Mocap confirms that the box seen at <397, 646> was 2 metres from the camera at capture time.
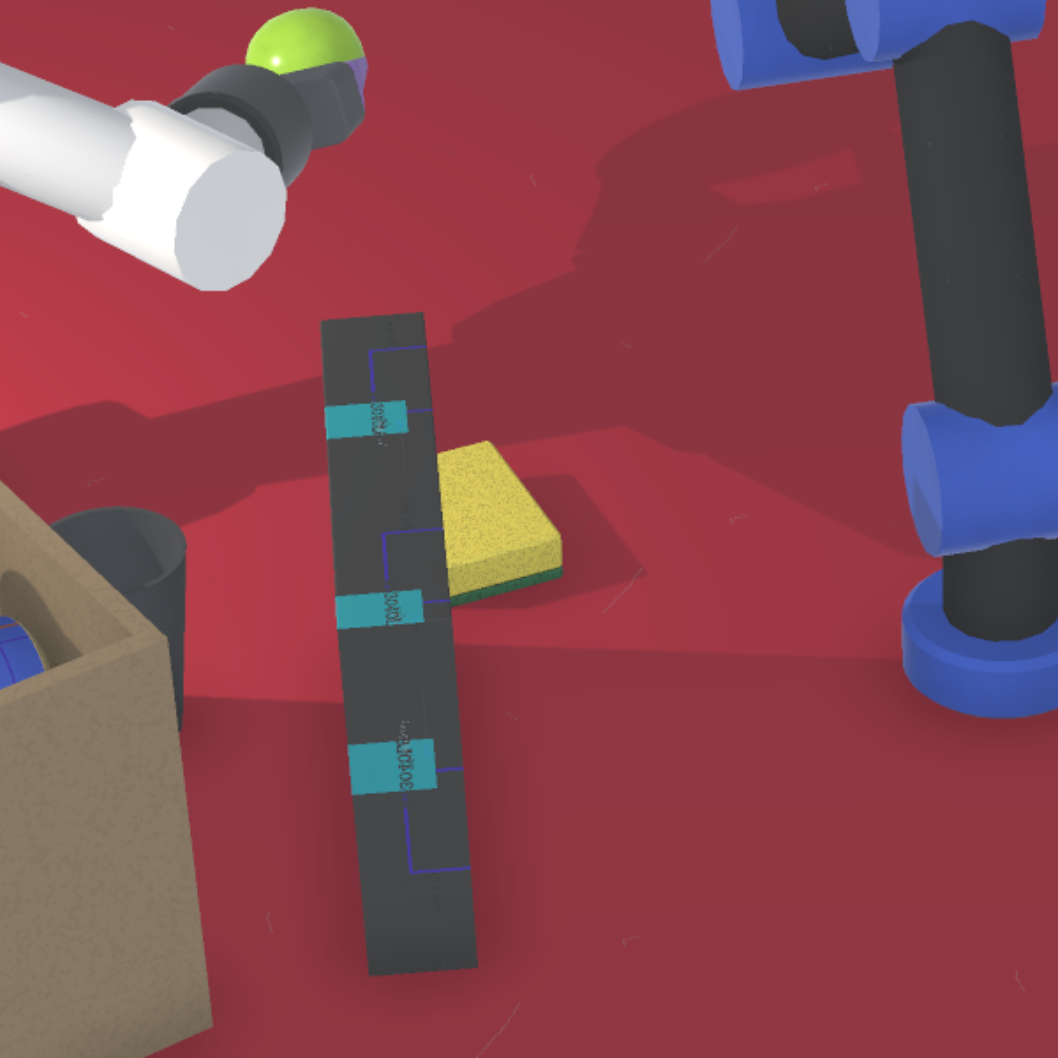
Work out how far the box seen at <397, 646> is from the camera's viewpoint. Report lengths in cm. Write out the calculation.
Depth = 200.0 cm (as stated)
No estimate is needed, so the answer is 200.0 cm.
